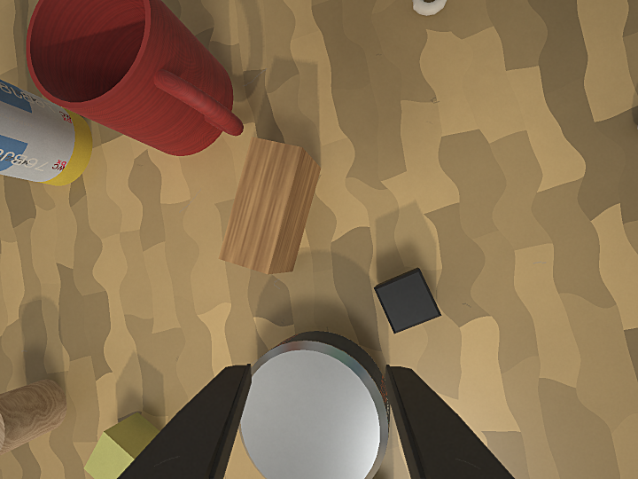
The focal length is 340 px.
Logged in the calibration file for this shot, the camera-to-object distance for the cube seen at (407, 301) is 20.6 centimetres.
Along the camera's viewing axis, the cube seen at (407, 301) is 20.6 centimetres out.
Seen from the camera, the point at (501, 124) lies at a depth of 22.7 centimetres.
